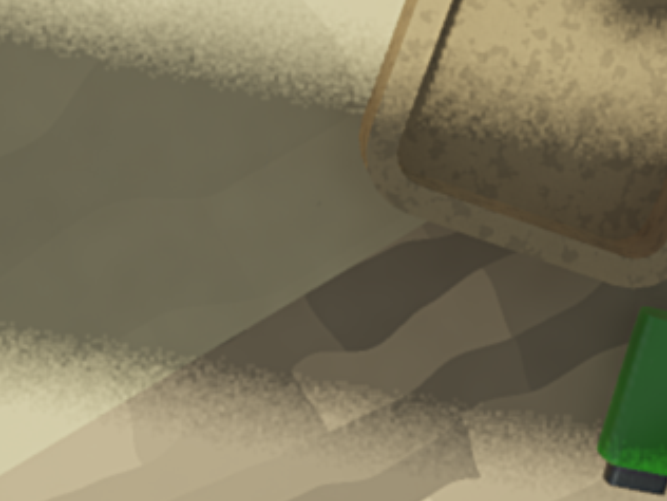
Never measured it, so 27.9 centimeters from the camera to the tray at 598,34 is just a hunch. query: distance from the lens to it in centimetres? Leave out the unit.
30.6
